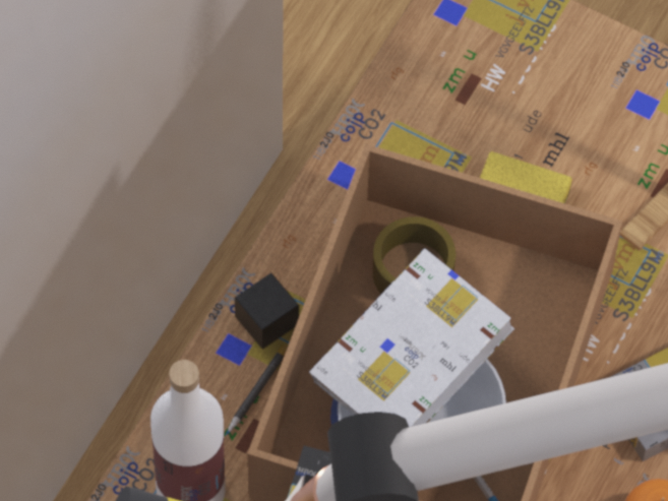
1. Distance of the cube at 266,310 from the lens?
3.69 meters
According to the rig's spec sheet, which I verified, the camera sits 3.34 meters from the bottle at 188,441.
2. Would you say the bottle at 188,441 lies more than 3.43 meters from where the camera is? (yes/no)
no
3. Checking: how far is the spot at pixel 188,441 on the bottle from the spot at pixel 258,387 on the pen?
0.24 meters
